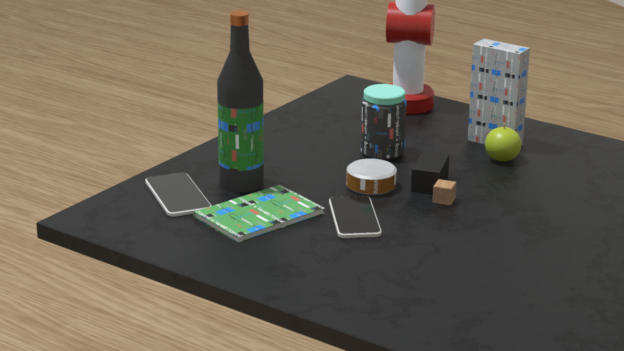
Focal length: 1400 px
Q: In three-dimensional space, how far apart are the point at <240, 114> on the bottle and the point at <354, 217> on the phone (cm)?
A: It's about 25 centimeters.
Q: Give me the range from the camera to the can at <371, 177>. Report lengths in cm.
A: I'd estimate 234 centimeters.
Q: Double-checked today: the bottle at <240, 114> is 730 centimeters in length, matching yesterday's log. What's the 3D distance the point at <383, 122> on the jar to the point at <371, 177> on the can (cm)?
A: Straight line: 16 centimeters.
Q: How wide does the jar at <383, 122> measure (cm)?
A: Just about 8 centimeters.
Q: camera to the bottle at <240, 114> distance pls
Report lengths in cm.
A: Roughly 230 centimeters from the viewpoint.
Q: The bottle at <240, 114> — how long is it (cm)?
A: 730 centimeters can't be right. It looks like about 31 centimeters.
